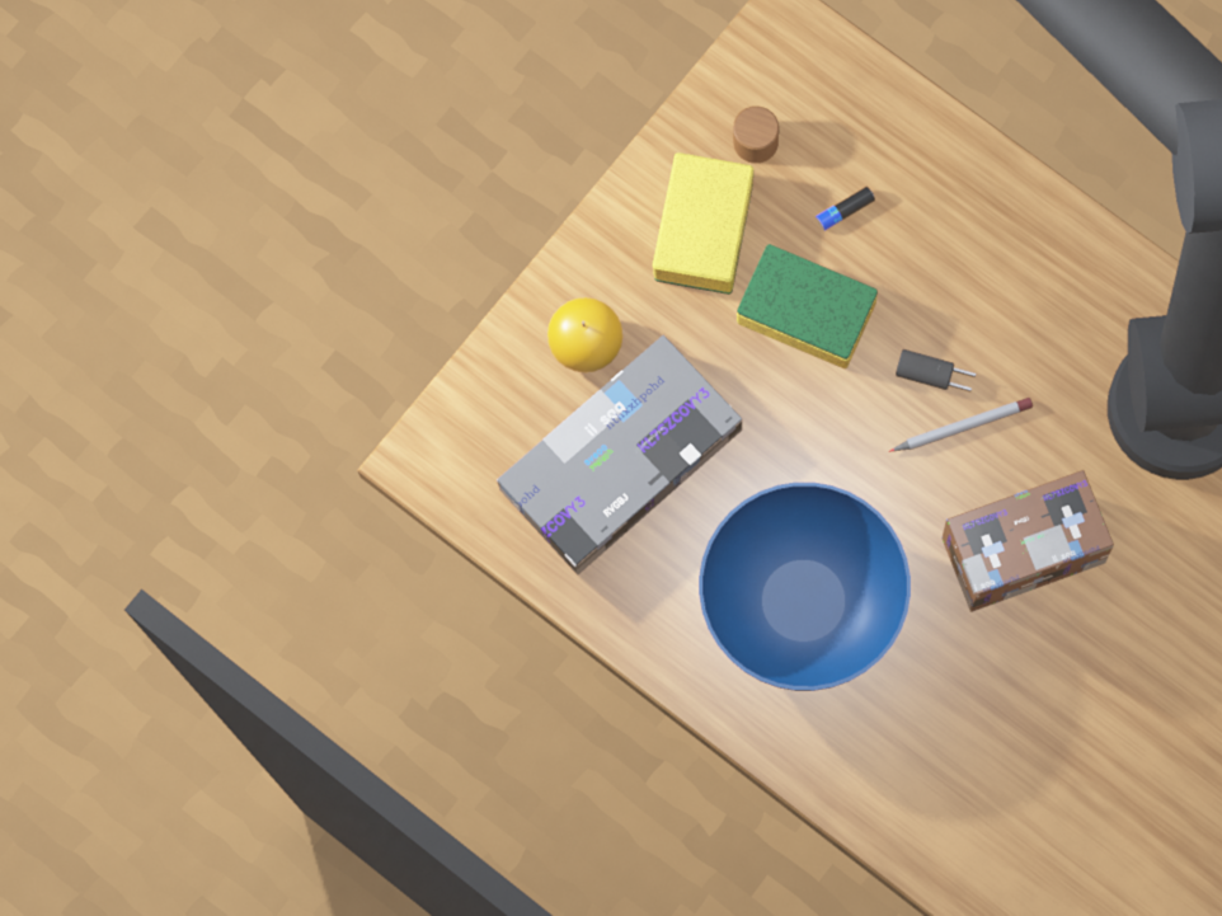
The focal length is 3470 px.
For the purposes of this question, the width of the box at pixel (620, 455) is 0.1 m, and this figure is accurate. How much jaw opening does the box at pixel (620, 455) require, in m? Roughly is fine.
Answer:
0.1 m
